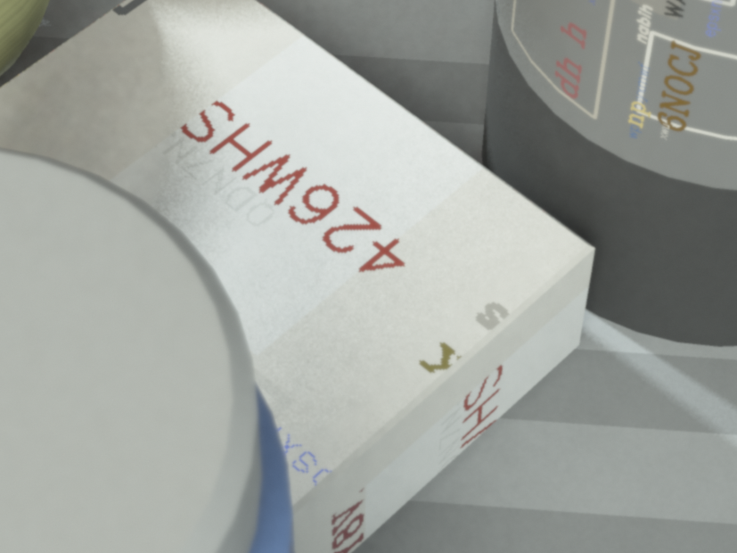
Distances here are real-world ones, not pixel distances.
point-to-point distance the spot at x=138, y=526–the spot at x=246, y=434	0.013 m.
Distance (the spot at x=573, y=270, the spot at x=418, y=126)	0.035 m.
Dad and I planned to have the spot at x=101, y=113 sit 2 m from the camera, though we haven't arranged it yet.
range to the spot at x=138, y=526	0.164 m.
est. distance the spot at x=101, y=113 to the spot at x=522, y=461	0.085 m.
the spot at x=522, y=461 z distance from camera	0.312 m.
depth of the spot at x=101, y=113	0.316 m.
